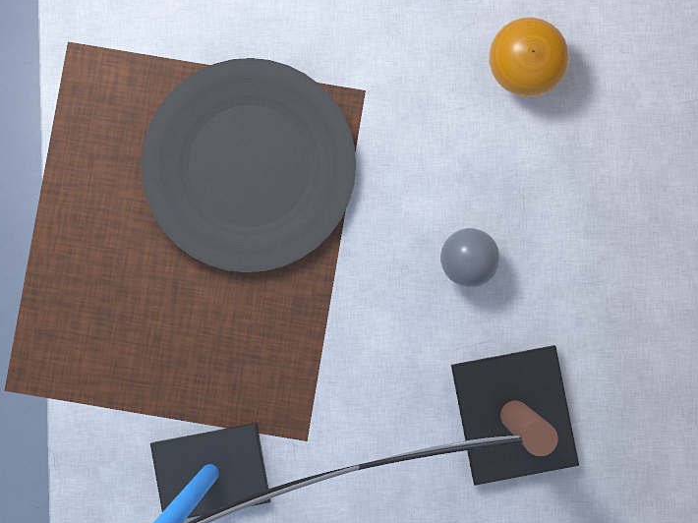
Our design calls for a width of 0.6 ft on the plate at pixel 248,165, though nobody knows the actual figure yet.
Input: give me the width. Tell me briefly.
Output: 0.7 ft or so.
